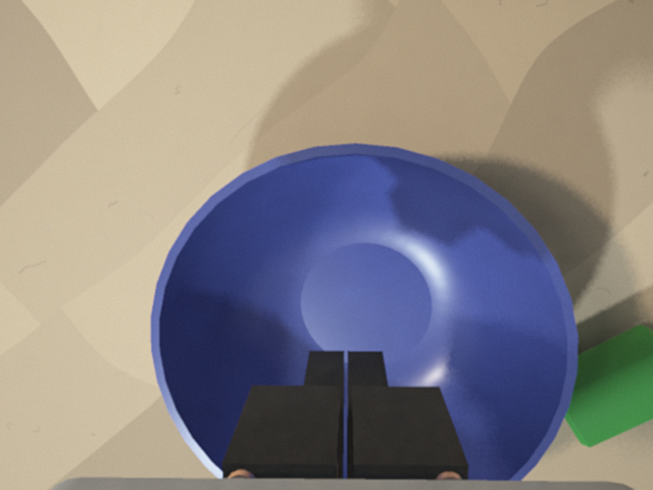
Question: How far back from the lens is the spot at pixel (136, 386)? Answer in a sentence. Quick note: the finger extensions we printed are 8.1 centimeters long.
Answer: The spot at pixel (136, 386) sits 24.3 centimeters from the camera.

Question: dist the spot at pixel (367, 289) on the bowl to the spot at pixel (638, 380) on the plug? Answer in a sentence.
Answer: A string stretched from the spot at pixel (367, 289) on the bowl to the spot at pixel (638, 380) on the plug would measure 10.1 centimeters.

